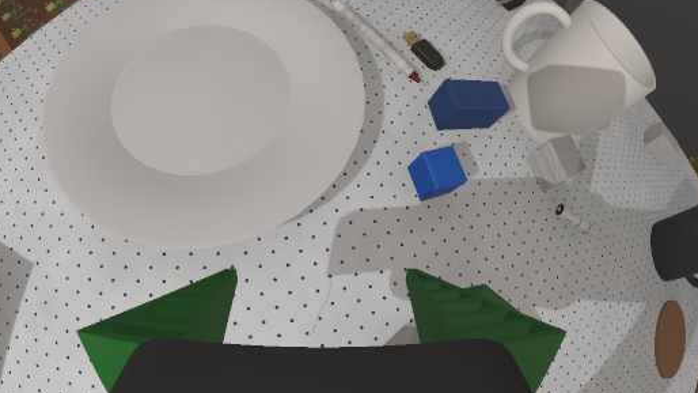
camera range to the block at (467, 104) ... 0.218 m
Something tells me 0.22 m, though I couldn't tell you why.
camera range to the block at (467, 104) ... 0.218 m
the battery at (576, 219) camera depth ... 0.241 m
